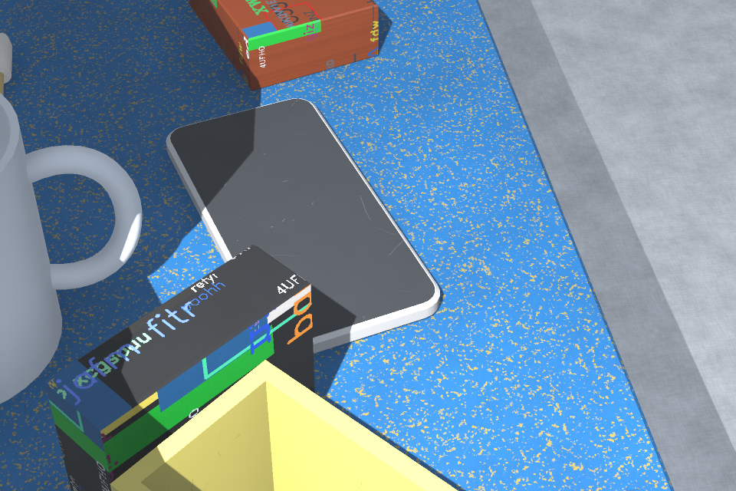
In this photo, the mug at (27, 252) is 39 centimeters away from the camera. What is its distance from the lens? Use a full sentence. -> Relative to the camera, the mug at (27, 252) sits at a depth of 39 centimeters.
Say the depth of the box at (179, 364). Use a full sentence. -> The camera is separated from the box at (179, 364) by 34.1 centimeters.
